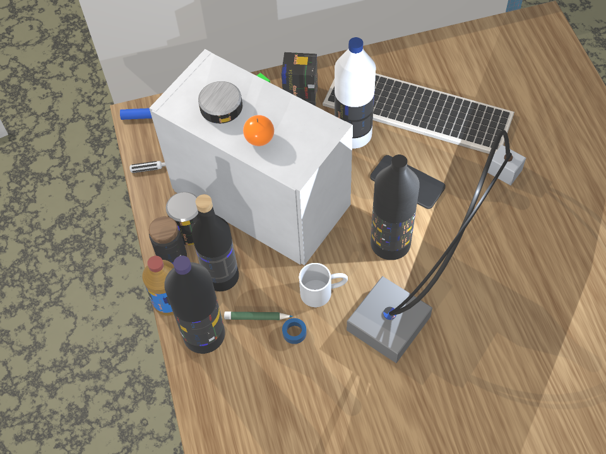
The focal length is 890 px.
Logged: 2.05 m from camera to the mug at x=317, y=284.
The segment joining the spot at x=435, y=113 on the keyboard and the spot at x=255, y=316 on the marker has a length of 0.71 m.
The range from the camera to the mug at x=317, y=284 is 2.05 m.
